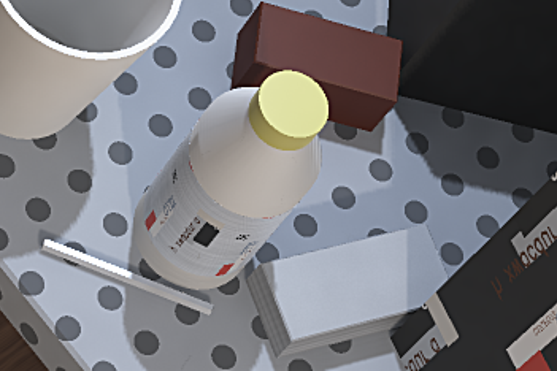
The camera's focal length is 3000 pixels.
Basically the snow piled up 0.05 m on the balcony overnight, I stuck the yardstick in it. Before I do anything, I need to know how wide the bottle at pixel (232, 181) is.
0.05 m
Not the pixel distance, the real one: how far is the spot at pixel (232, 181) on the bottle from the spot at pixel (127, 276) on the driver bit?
0.09 m
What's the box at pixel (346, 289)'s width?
0.04 m
